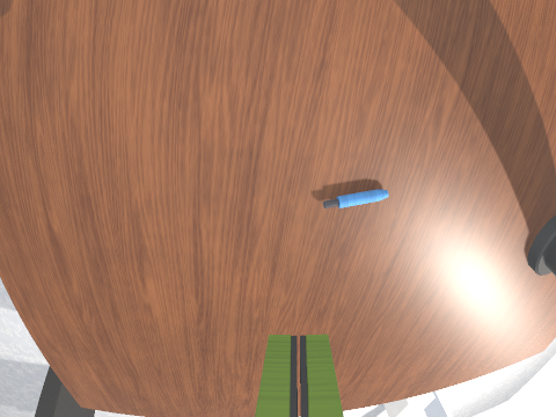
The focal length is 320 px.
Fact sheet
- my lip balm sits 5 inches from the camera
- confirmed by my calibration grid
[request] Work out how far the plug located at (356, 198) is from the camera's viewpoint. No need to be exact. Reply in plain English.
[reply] The camera is separated from the plug located at (356, 198) by 9 inches.
